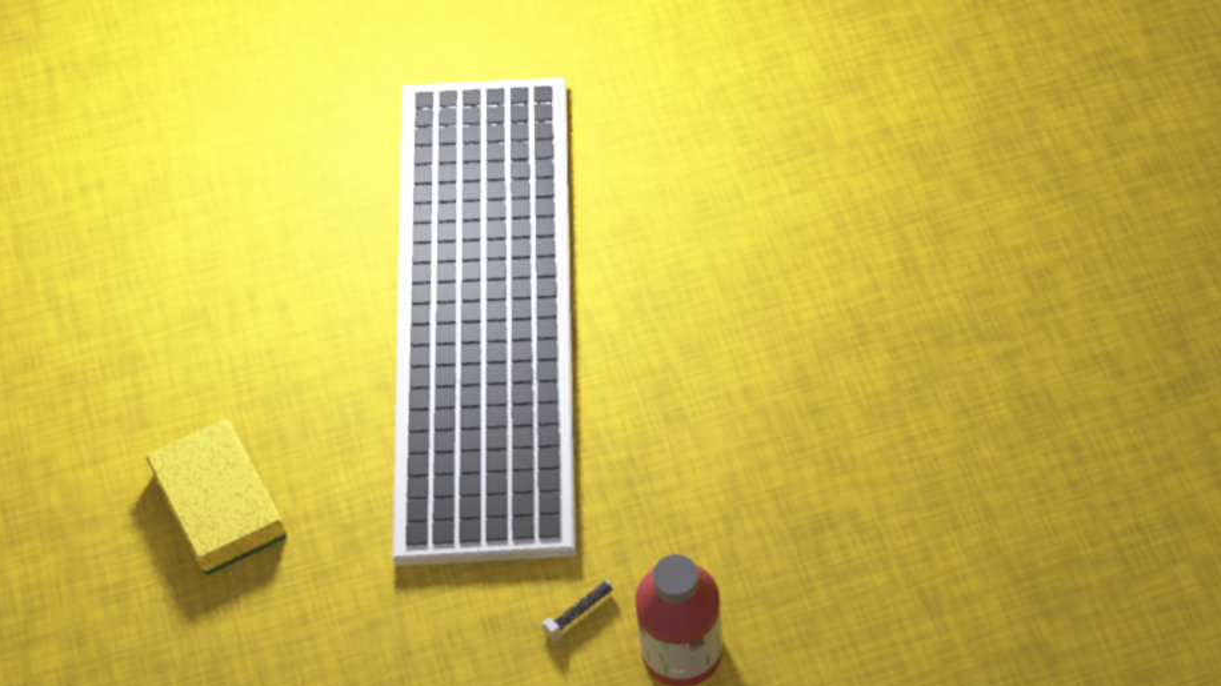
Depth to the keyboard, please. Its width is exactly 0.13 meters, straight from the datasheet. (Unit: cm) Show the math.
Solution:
True size ≈ 13.0 cm (given)
Edge pixels: (399, 324), (570, 320)
Size in pixels = √((570 − 399)² + (324 − 320)²) = 171 px
Focal length ≈ 2270 px
Depth = focal length × true size ÷ size in pixels = 2270 × 13.0 ÷ 171 = 172.6 cm
